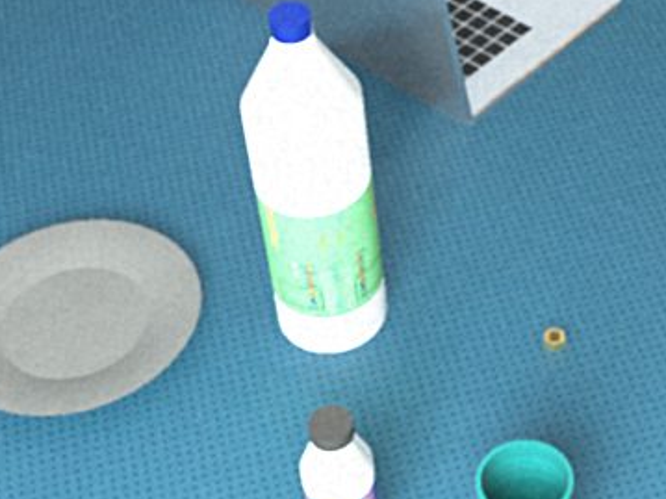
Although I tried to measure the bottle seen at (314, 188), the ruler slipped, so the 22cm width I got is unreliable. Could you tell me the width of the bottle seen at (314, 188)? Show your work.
Depth ~ 128.1 cm
Edges: (254, 184), (370, 168)
Size in the image = sqrt((370 - 254)**2 + (184 - 168)**2) = 117 px
Focal length ~ 1730 px
Actual size = depth * size in the image / focal length = 128.1 * 117 / 1730 = 8.7 cm
